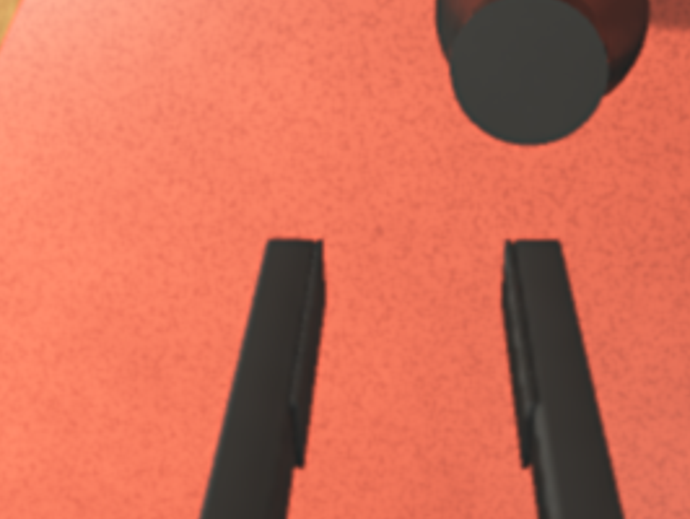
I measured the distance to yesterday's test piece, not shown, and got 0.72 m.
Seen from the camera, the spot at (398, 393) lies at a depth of 0.395 m.
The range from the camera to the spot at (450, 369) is 0.382 m.
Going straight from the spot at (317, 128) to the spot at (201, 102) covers 0.049 m.
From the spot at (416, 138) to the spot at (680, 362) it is 0.143 m.
